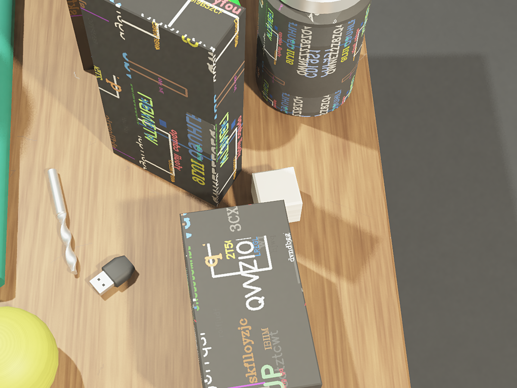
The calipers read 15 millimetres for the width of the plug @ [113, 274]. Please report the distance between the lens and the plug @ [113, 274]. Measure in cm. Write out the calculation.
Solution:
Physical span = 1.5 cm, as given
Edges: (104, 265), (119, 285)
Span in pixels = √((119 - 104)² + (285 - 265)²) = 25 px
Focal length ≈ 860 px
Distance from the camera = focal length · physical span / span in pixels = 860 · 1.5 / 25 = 51.6 cm
